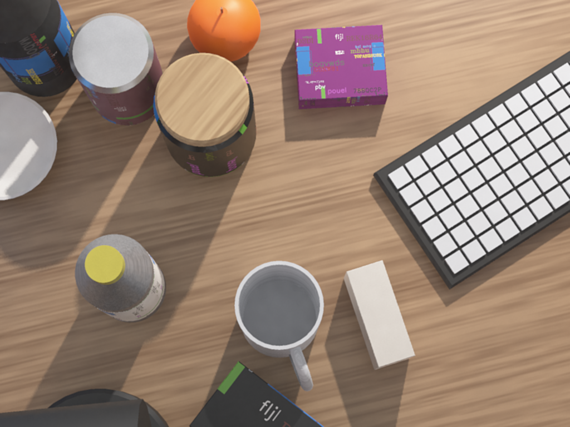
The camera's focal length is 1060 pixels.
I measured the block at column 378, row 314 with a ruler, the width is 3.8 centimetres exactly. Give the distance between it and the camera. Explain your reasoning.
Real size: about 3.8 cm (from the question)
Edge pixels: (358, 321), (398, 308)
Size in the image = sqrt((398 - 358)^2 + (321 - 308)^2) = 42 px
Distance from the camera = focal length * real size / size in the image = 1060 * 3.8 / 42 = 95.9 cm
